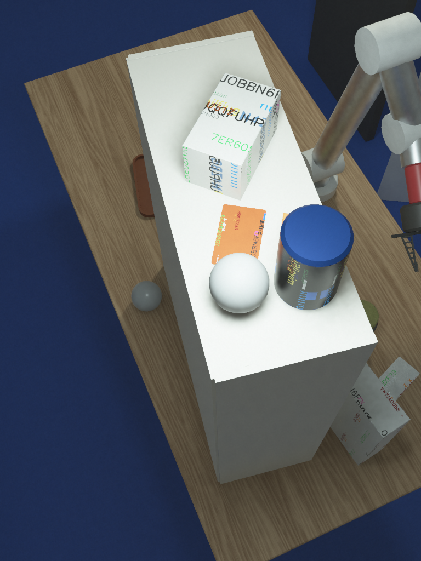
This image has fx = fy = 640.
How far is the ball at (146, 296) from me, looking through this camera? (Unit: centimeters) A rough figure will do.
135
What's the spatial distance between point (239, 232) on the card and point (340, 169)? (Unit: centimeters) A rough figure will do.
76
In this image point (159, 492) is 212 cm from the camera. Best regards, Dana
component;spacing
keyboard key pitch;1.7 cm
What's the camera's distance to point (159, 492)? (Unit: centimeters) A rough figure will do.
212
